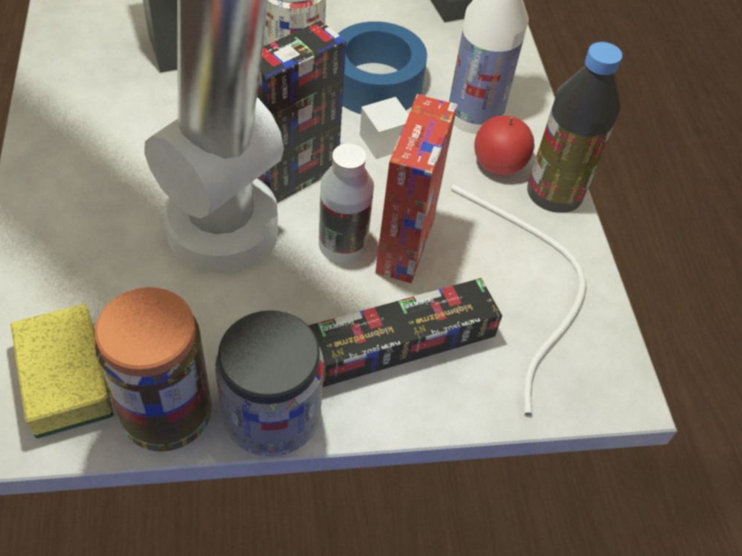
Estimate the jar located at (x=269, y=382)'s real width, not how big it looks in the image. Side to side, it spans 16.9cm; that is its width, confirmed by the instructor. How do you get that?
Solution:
True size = 16.9 cm (your figure)
There's nothing to calculate: the width is 16.9 cm.
